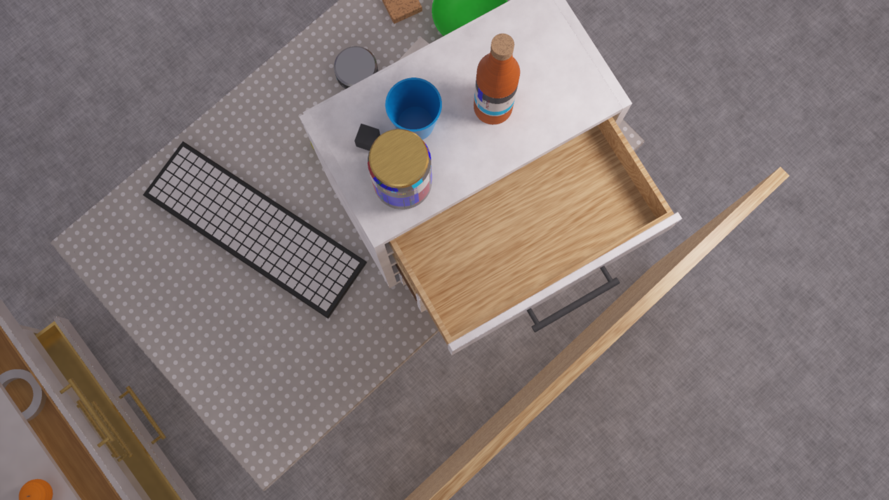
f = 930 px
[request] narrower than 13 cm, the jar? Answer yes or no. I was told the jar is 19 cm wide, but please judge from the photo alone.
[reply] Yes
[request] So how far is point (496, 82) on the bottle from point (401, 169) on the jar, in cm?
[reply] 17 cm
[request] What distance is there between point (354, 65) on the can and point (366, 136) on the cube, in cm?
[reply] 49 cm
